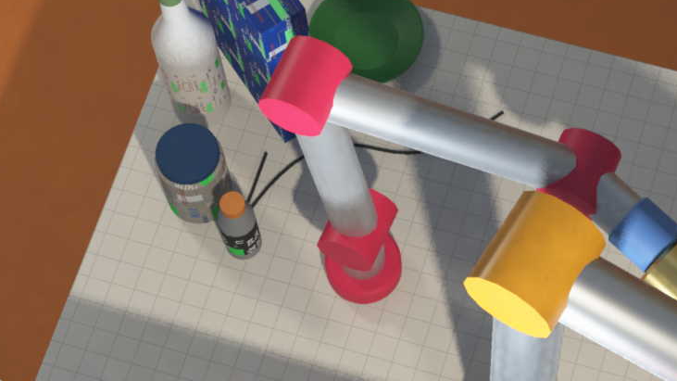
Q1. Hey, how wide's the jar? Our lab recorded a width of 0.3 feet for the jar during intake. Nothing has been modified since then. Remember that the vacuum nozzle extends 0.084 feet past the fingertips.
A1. 0.3 feet

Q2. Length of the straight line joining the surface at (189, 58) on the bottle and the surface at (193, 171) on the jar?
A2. around 0.5 feet

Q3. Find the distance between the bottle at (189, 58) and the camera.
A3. around 9.2 feet

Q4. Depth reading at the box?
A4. around 8.8 feet

